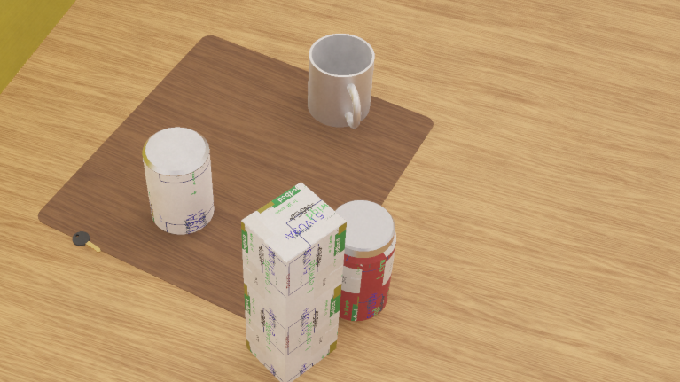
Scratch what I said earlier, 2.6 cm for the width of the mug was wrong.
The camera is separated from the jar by 100.7 cm.
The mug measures 7.8 cm across.
